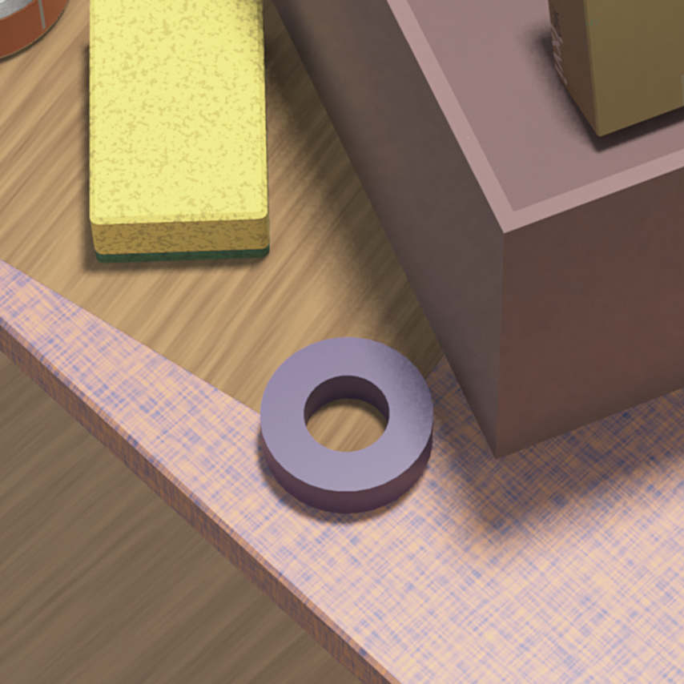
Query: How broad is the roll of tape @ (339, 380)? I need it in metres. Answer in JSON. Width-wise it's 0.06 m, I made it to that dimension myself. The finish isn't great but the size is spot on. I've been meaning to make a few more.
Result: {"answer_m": 0.06}
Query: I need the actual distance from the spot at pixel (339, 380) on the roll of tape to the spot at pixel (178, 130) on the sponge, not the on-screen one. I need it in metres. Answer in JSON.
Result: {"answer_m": 0.11}
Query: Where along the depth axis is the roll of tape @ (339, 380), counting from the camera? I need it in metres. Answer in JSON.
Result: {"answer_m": 1.36}
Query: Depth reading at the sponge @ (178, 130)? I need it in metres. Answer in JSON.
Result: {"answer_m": 1.39}
